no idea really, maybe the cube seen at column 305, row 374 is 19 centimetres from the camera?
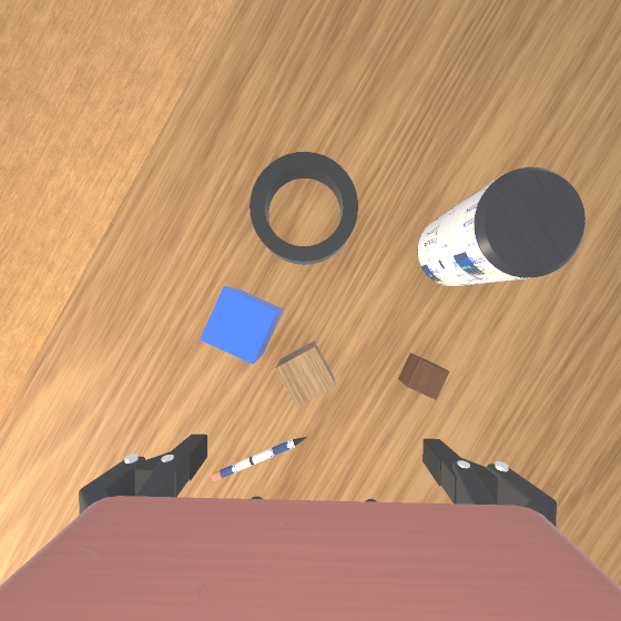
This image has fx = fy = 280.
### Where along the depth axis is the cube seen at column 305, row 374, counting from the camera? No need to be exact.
26 centimetres or so.

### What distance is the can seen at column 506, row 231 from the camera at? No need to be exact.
It's about 18 centimetres away.

